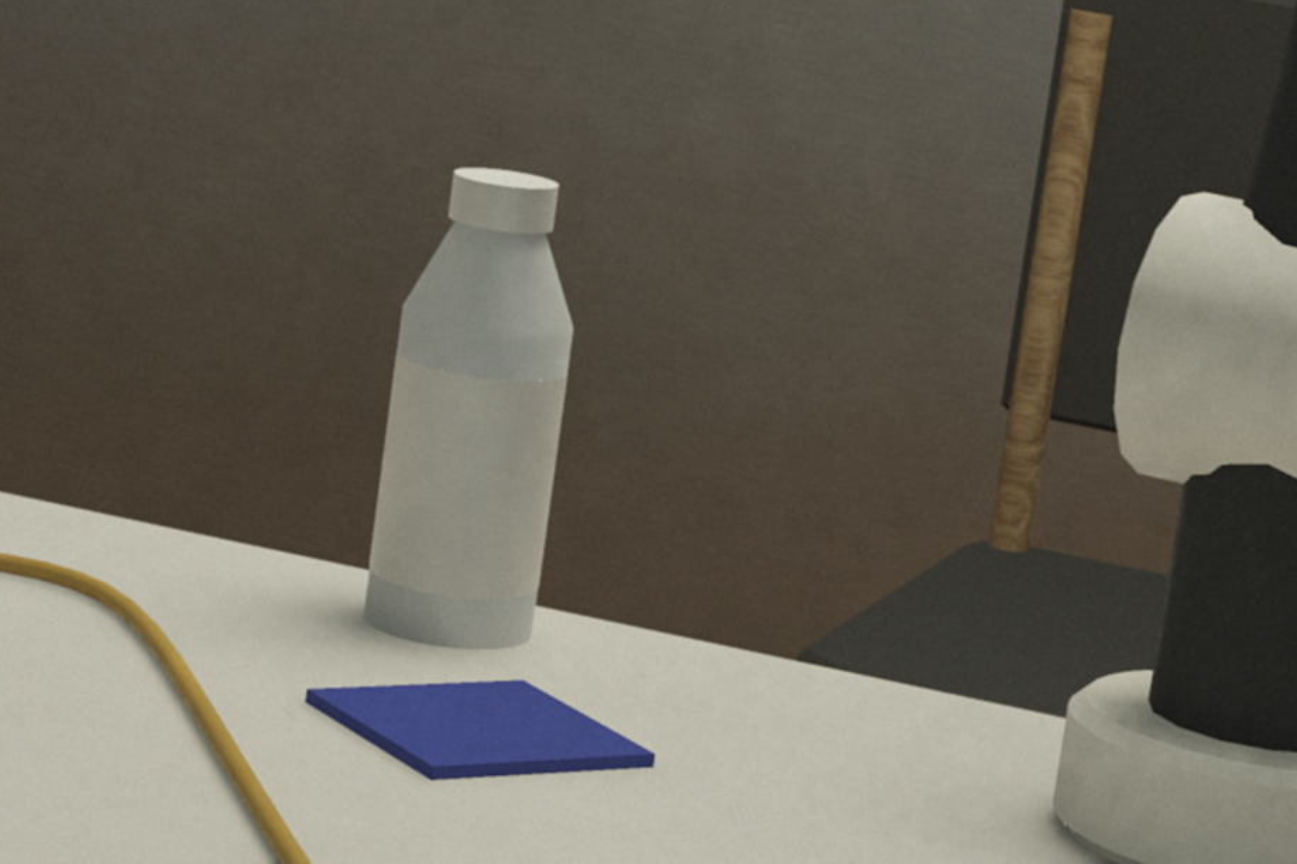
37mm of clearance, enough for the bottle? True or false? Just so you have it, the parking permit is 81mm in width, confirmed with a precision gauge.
false
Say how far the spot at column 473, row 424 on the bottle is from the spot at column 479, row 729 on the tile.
about 112mm
